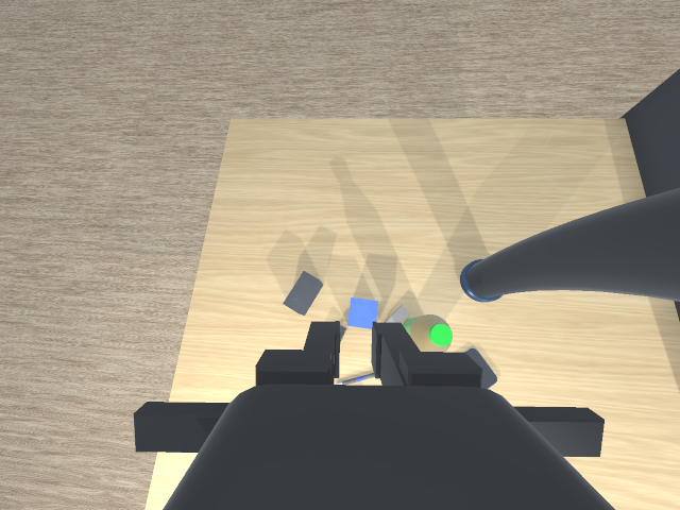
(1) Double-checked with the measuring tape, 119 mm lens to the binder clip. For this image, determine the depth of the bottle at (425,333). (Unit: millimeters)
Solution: 405 mm
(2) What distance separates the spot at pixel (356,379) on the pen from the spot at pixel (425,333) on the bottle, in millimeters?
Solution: 208 mm
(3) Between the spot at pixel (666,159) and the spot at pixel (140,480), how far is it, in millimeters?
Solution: 2243 mm
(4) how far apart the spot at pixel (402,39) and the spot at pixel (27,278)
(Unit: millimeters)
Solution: 2983 mm
